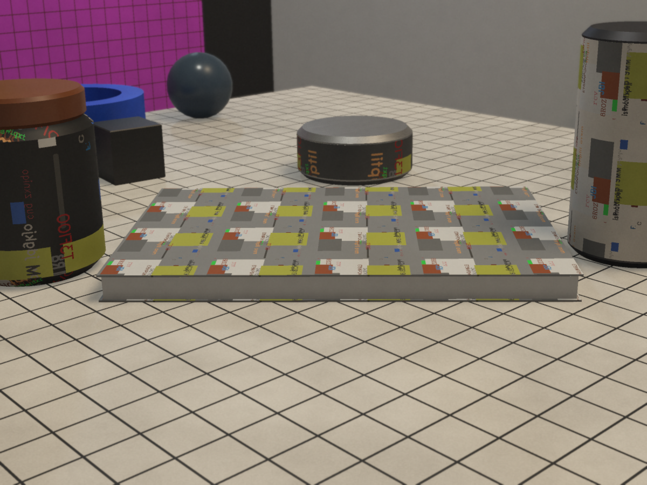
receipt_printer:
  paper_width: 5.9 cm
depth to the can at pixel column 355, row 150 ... 65 cm
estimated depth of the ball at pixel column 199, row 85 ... 86 cm
